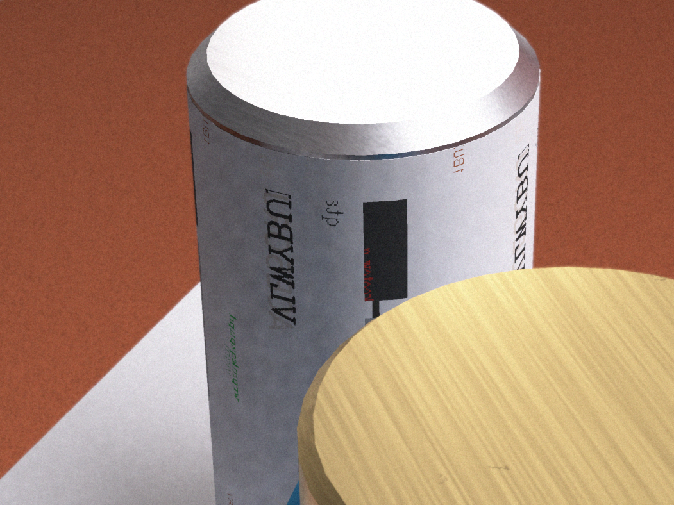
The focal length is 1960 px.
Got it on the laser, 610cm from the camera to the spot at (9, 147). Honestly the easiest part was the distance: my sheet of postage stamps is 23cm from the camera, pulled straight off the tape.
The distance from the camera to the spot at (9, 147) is 610cm.
